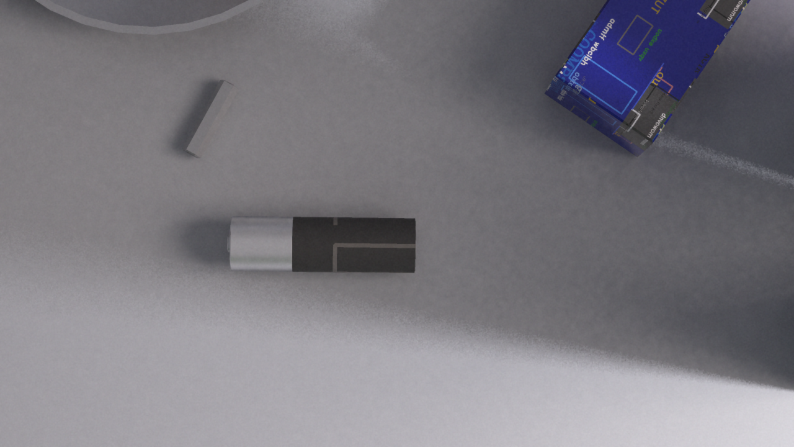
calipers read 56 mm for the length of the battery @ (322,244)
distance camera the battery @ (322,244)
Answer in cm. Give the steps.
True size = 5.6 cm, as given
Endpoints: (227, 243), (415, 245)
Size in pixels = √((415 - 227)² + (245 - 243)²) = 188 px
Focal length ≈ 1960 px
Depth = focal length · true size / size in pixels = 1960 · 5.6 / 188 = 58.4 cm
